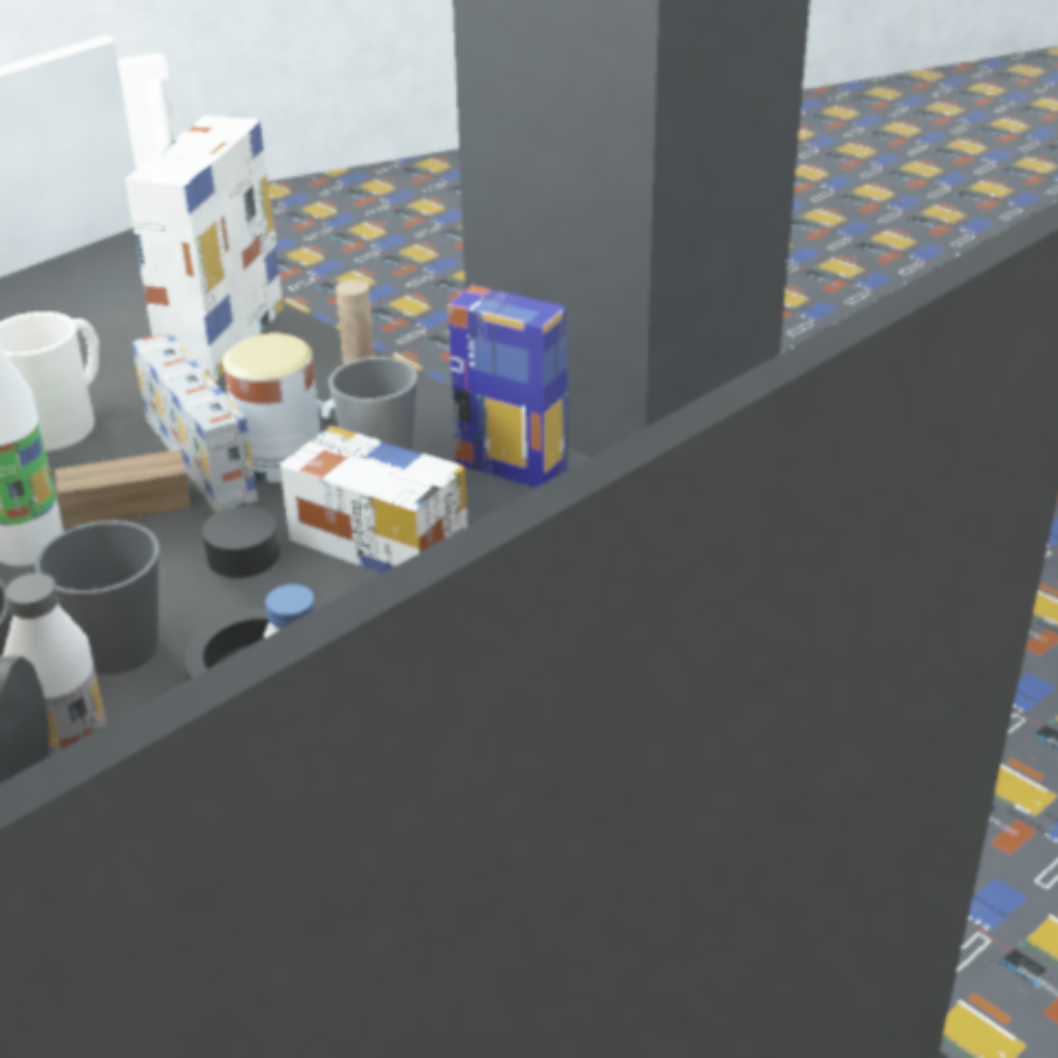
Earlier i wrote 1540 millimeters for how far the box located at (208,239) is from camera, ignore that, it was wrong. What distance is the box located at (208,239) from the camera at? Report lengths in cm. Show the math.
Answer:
True size ≈ 23.5 cm
Opposite edges: (190, 128), (220, 375)
Size in the image = √((220 - 190)² + (375 - 128)²) = 249 px
Focal length ≈ 1550 px
Depth = focal length · true size / size in the image = 1550 · 23.5 / 249 = 146.3 cm
